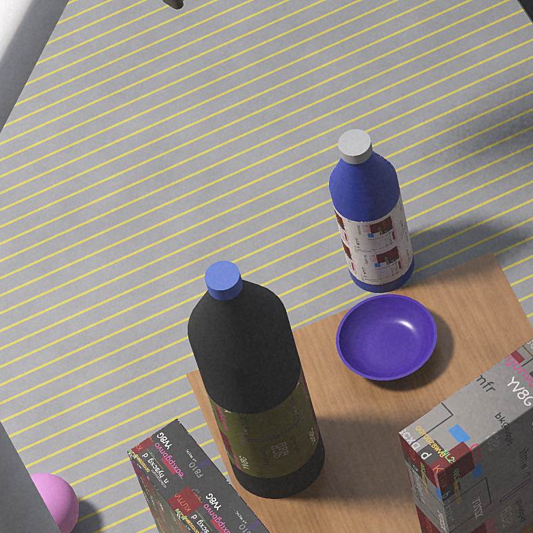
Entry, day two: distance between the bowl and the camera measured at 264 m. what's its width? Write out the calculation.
264 m can't be right, so I'll go by the picture.
Distance ≈ 264.5 cm
Endpoints: (336, 337), (436, 337)
Size in the image = 436 - 336 = 100 px
Focal length ≈ 2800 px
True size = distance * size in the image / focal length = 264.5 * 100 / 2800 = 9.4 cm
